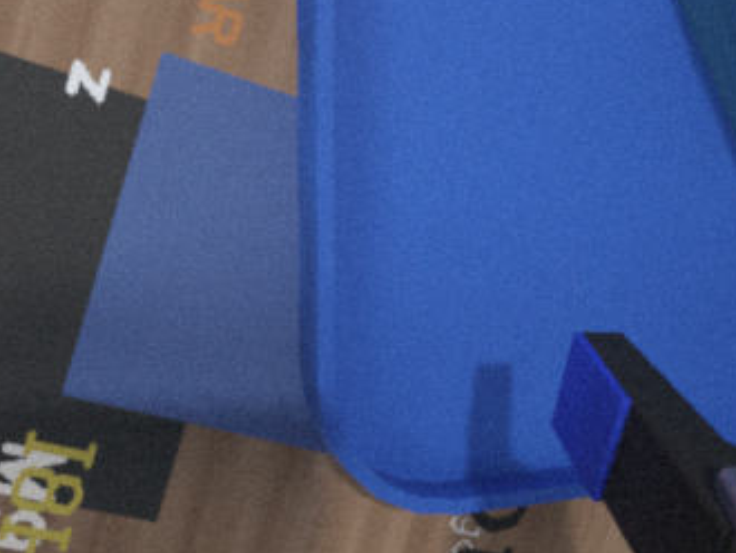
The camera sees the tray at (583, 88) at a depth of 15.7 cm.
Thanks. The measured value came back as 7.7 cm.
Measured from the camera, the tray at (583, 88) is 7.7 cm away.
